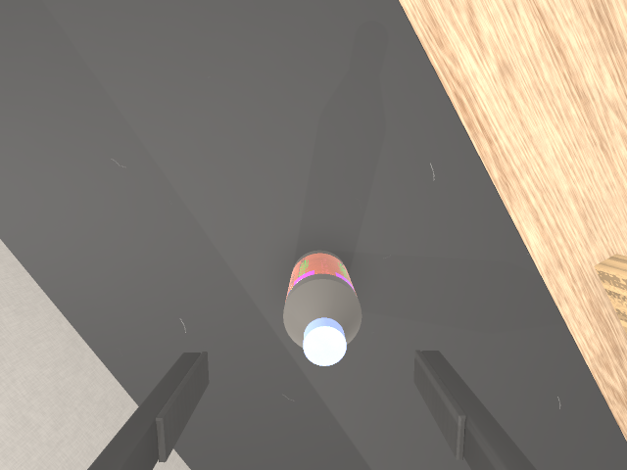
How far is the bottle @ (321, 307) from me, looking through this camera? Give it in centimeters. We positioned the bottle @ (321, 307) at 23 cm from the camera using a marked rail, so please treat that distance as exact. 23 cm
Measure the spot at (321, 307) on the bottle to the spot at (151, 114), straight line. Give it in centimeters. Roughly 27.7 cm
